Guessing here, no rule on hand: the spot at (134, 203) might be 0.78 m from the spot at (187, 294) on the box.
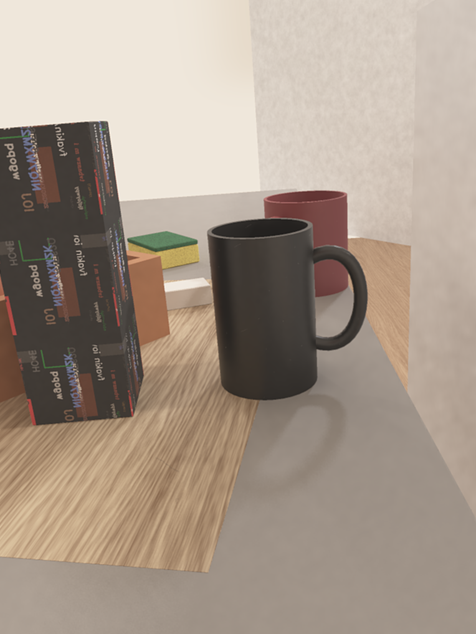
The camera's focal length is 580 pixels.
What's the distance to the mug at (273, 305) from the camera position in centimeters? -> 37.7 centimeters
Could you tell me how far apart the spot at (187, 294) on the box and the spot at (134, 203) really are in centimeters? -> 88.6 centimeters
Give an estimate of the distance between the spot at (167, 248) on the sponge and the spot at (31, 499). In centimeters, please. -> 49.3 centimeters
